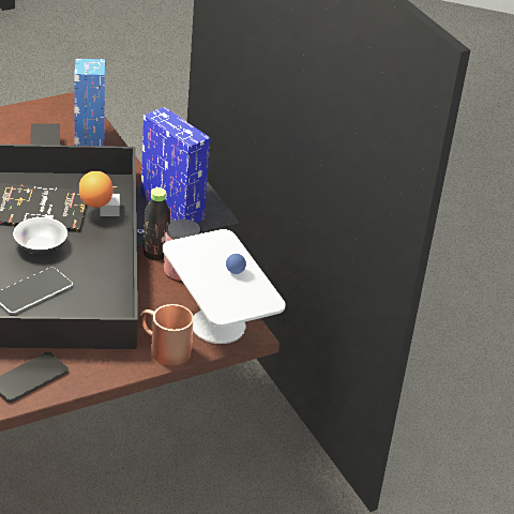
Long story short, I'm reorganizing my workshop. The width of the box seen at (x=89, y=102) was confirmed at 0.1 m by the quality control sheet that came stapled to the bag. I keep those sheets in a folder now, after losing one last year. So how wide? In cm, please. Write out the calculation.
Physical size = 10.0 cm (given)
There's nothing to calculate: the width is 10.0 cm.
